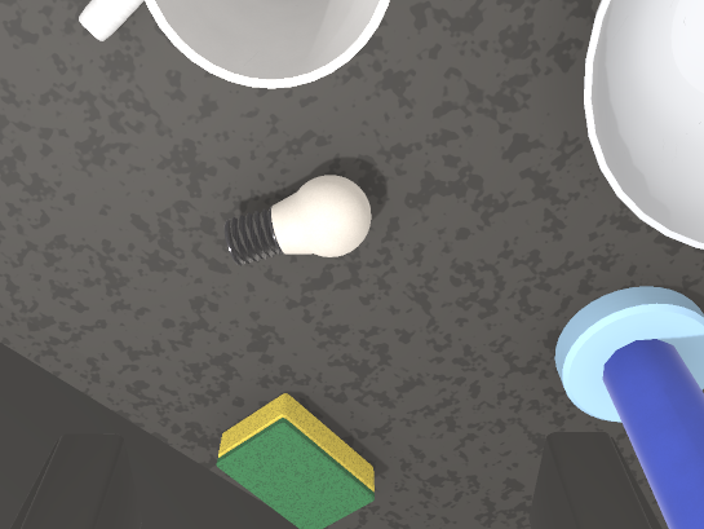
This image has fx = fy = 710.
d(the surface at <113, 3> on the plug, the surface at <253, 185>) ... 11.1 centimeters
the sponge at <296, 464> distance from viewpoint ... 44.5 centimeters
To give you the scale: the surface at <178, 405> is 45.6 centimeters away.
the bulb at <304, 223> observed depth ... 34.3 centimeters
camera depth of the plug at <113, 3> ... 31.1 centimeters
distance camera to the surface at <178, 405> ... 45.6 centimeters
